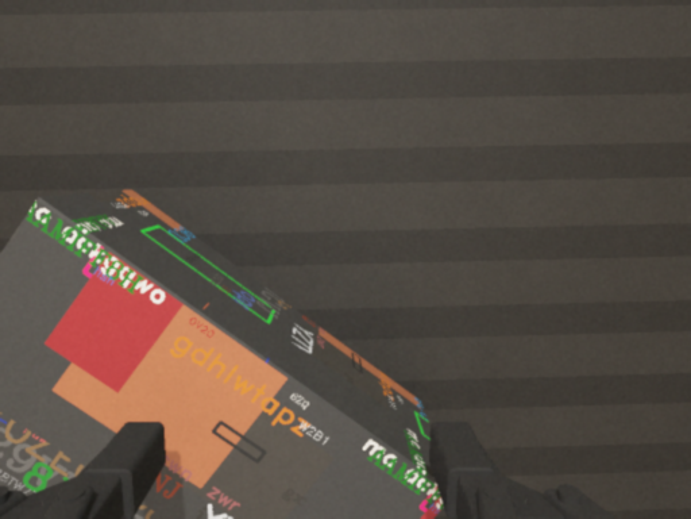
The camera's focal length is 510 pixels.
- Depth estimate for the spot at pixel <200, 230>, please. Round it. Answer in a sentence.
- Seen from the camera, the spot at pixel <200, 230> lies at a depth of 20 cm.
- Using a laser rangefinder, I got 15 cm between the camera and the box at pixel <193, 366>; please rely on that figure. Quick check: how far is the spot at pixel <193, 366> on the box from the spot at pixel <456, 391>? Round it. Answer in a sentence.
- Measured in 3D, the distance from the spot at pixel <193, 366> on the box to the spot at pixel <456, 391> is 12 cm.
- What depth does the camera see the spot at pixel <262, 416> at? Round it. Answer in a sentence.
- The camera sees the spot at pixel <262, 416> at a depth of 15 cm.
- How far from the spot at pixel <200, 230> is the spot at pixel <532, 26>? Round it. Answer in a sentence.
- The straight-line distance between the spot at pixel <532, 26> and the spot at pixel <200, 230> is 16 cm.
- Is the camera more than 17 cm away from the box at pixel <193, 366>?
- No.
